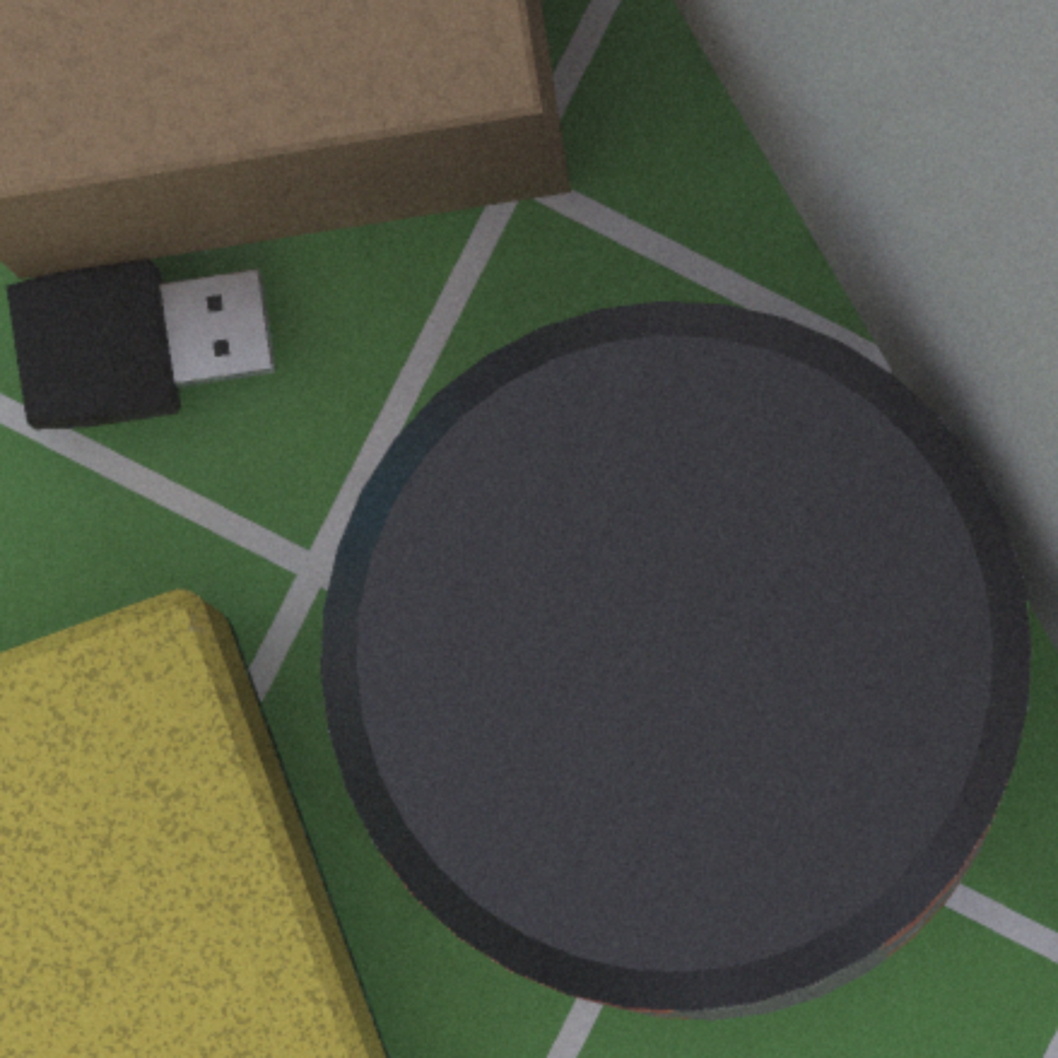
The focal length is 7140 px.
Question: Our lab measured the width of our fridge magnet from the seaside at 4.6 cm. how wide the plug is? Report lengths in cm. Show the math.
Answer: Distance from the camera ≈ 84.0 cm
Edges: (130, 260), (154, 415)
Span in pixels = √((154 − 130)² + (415 − 260)²) = 157 px
Actual span = distance from the camera × span in pixels / focal length = 84.0 × 157 / 7140 = 1.8 cm
